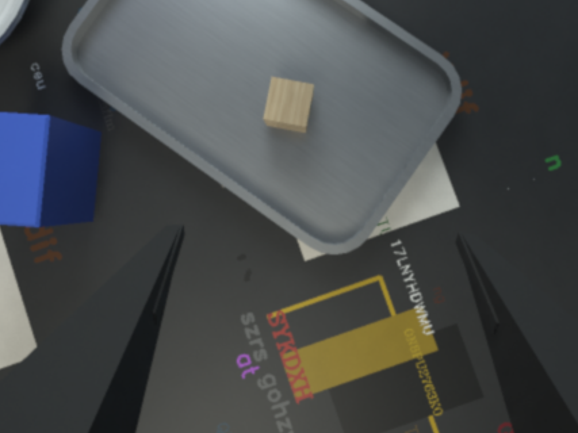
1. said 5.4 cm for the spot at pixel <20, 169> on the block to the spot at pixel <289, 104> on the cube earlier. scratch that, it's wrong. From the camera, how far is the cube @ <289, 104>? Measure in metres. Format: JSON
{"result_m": 0.237}
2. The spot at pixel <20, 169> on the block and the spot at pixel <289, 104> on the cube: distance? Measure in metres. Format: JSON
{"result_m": 0.128}
